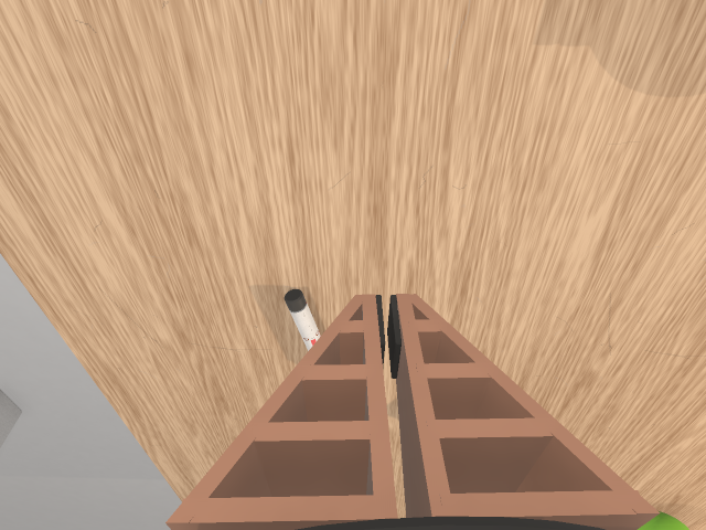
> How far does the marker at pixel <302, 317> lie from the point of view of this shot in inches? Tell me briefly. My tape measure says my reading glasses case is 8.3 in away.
Somewhere near 11.2 in.
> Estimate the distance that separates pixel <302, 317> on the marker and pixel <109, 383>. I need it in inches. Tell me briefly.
Estimated: 7.6 in.
